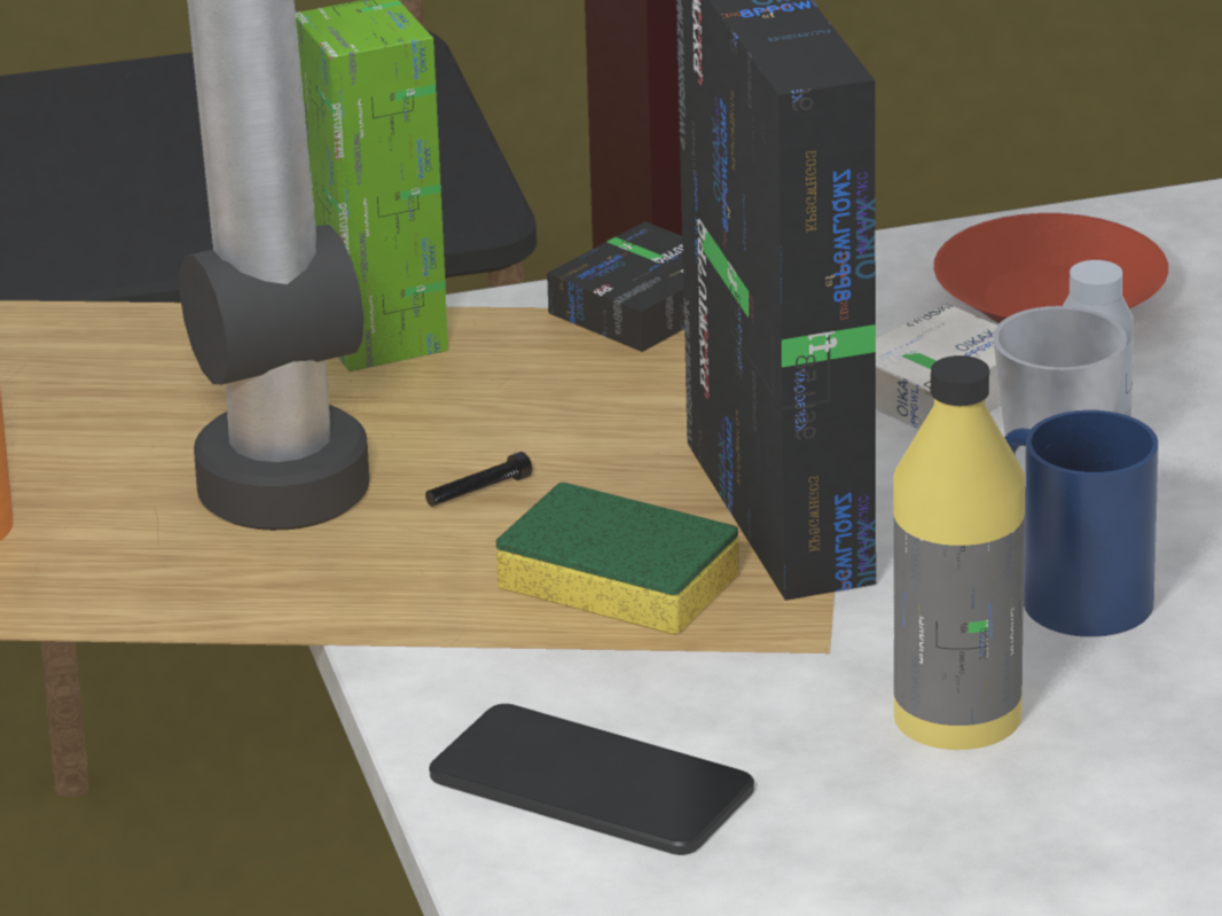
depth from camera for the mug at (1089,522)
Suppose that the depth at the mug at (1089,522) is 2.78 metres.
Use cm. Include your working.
Depth ≈ 278.0 cm (given)
So the depth is 278.0 cm.
